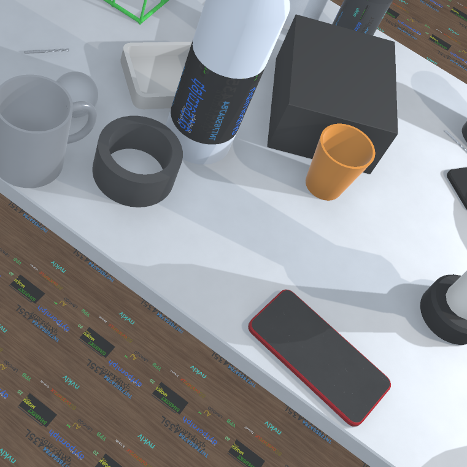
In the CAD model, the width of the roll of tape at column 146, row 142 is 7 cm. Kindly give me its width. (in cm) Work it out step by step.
Real span ~ 7.0 cm, as given
Answer: 7.0 cm
